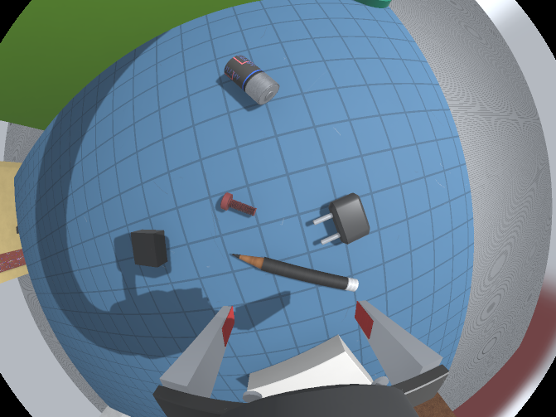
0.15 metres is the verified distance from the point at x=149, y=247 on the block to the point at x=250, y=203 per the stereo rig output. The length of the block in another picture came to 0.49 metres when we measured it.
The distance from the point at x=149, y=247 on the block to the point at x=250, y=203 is 0.15 metres.
